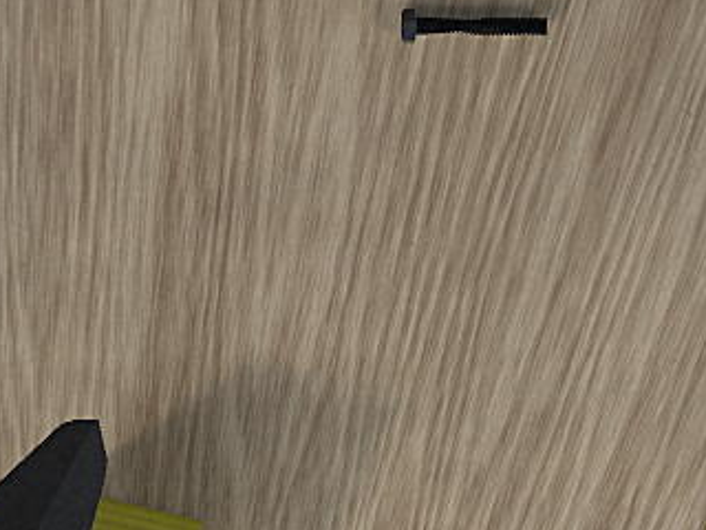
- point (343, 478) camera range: 286 mm
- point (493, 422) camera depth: 276 mm
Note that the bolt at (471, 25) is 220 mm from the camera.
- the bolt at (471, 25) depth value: 220 mm
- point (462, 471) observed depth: 291 mm
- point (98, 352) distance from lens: 272 mm
